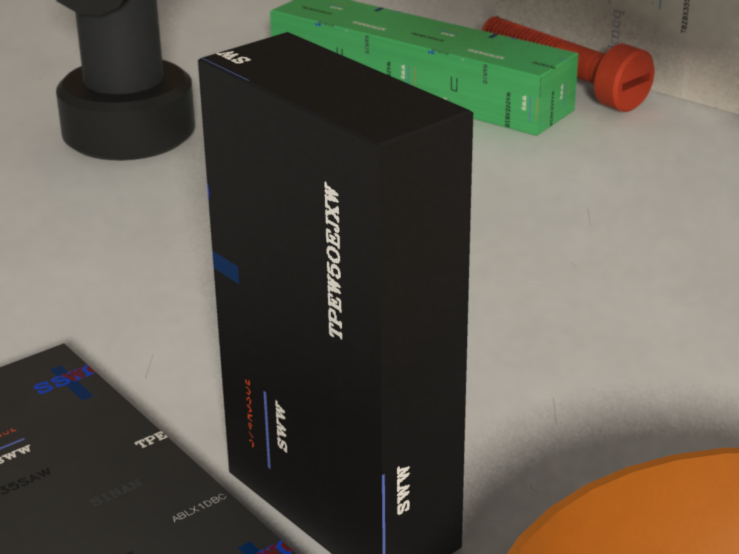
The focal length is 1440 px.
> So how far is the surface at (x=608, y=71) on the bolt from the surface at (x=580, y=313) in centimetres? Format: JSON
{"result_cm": 22.8}
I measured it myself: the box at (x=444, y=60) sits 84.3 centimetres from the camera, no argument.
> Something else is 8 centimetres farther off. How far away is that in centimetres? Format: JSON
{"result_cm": 92.3}
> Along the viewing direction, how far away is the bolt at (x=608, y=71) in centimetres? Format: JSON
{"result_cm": 83.7}
